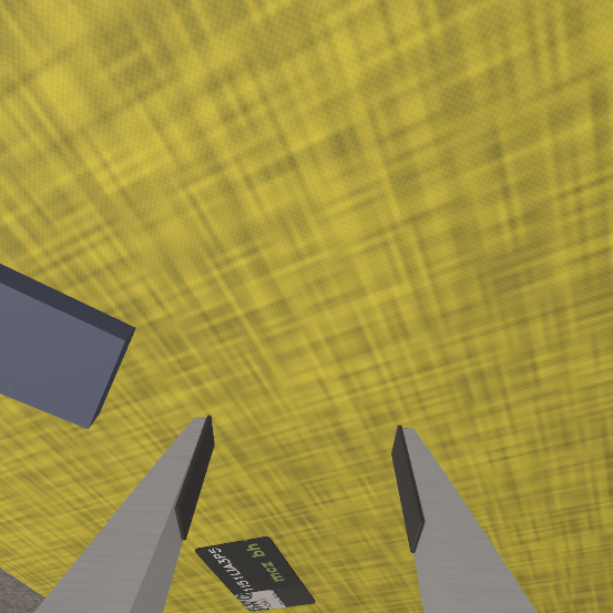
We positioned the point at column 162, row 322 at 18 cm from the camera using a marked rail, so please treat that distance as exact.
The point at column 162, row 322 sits 18 cm from the camera.
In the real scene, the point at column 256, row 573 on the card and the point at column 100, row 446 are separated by 16 cm, point to point.
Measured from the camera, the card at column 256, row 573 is 28.7 cm away.
